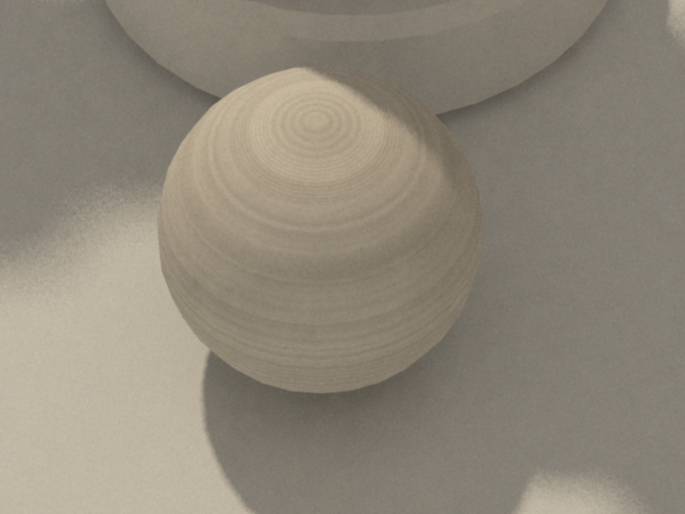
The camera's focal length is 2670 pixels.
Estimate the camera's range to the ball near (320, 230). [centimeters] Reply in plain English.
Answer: About 51.5cm from the camera.
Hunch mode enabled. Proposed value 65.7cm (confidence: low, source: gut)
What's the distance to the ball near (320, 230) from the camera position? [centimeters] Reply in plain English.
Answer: I'd estimate 51.5cm.
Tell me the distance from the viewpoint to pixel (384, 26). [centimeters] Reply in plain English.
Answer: Around 58.5cm.
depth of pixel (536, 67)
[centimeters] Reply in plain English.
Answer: The camera is 61.3cm from pixel (536, 67).
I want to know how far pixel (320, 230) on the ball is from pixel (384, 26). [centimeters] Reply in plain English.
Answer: About 8.4cm, straight-line.
